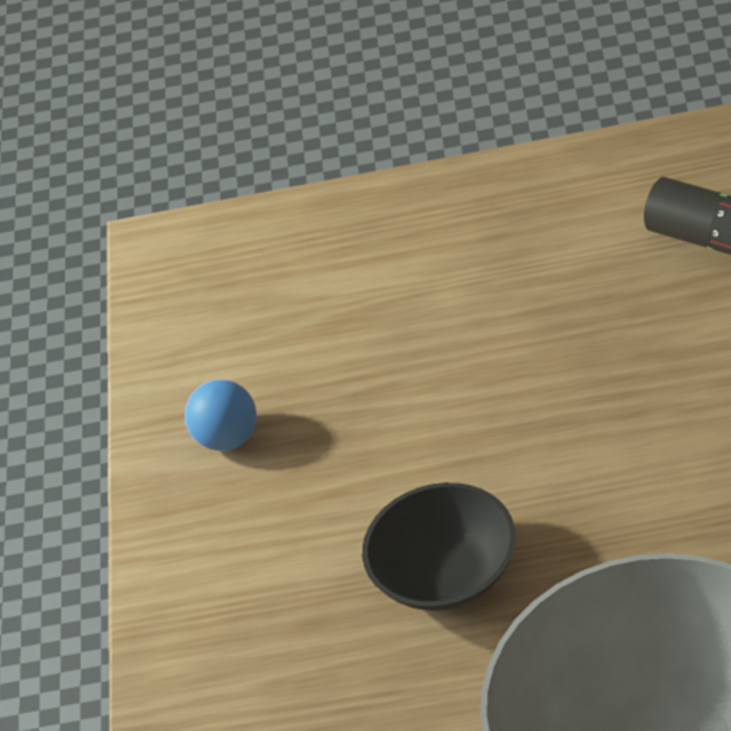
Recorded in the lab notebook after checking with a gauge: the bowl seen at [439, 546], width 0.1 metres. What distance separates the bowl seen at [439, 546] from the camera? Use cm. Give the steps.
Real size = 10.0 cm (your figure)
Opposite edges: (362, 546), (514, 546)
Size in pixels = 514 − 362 = 152 px
Focal length ≈ 2590 px
Depth = focal length × real size / size in pixels = 2590 × 10.0 / 152 = 170.4 cm
